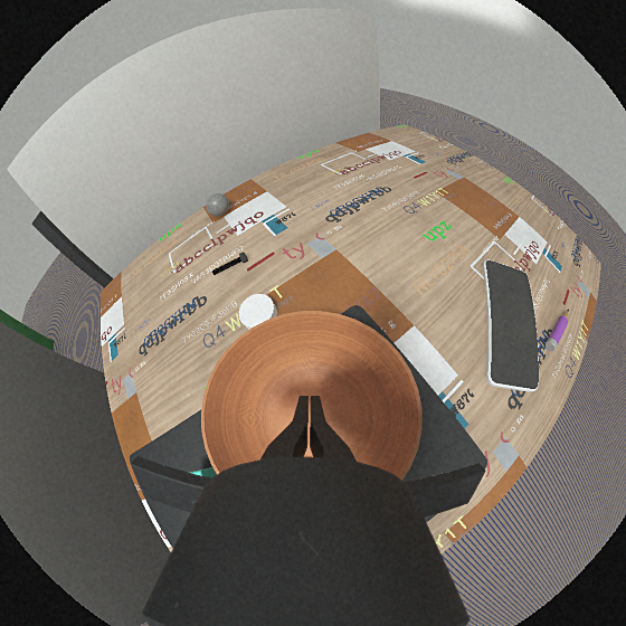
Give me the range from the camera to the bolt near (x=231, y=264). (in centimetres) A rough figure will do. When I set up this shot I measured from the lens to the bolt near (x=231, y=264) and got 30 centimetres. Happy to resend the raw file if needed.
30 centimetres.
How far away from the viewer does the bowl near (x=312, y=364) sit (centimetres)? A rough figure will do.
22 centimetres.
